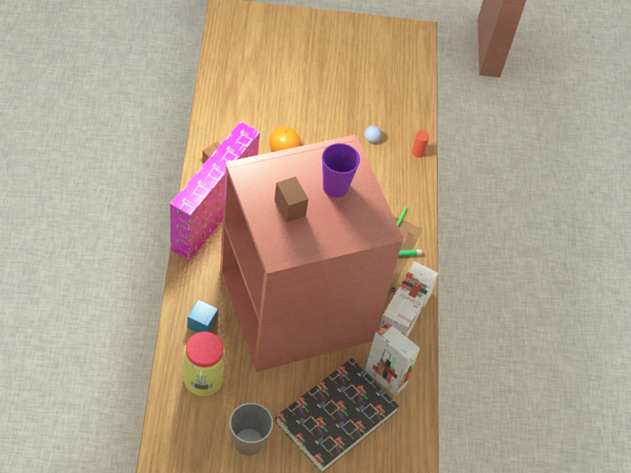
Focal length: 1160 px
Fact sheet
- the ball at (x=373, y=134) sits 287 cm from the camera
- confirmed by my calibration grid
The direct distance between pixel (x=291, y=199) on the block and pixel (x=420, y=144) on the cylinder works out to 72 cm.
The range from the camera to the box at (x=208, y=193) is 254 cm.
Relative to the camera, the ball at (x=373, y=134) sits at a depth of 287 cm.
